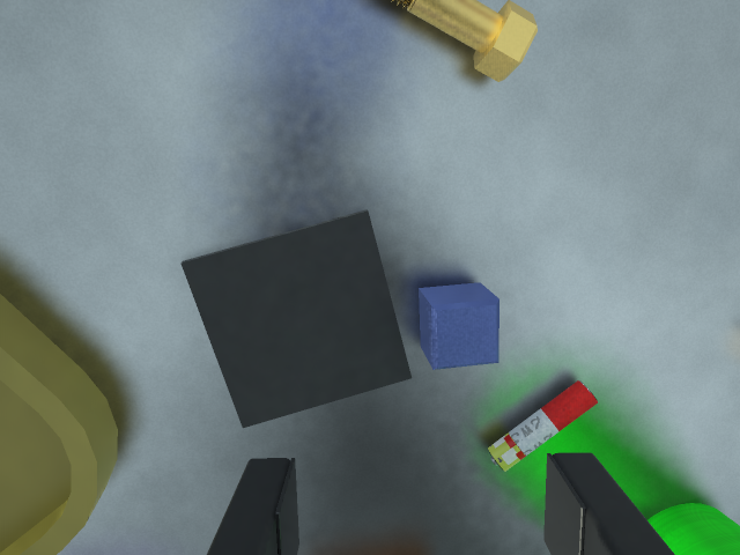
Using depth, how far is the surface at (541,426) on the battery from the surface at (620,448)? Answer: 4.4 cm
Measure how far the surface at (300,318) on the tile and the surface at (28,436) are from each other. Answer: 10.1 cm
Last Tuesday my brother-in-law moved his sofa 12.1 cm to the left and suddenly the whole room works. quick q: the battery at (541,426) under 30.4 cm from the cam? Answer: yes
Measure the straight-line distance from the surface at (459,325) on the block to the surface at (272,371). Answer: 6.7 cm
